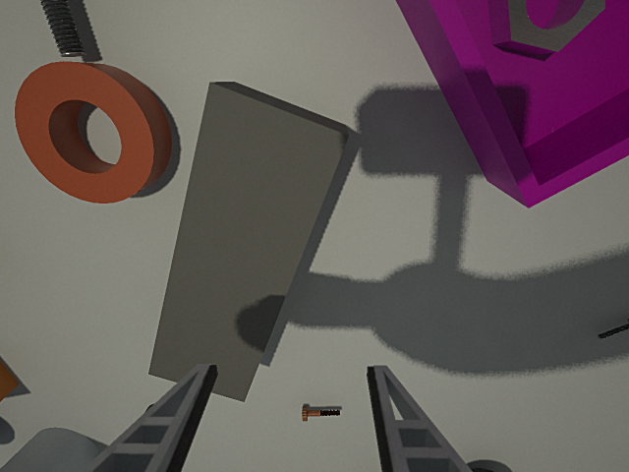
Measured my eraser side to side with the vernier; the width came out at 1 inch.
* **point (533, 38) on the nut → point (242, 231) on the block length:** 5 inches.
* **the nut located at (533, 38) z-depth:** 5 inches.
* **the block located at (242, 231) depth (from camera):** 6 inches.
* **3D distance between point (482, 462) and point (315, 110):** 11 inches.
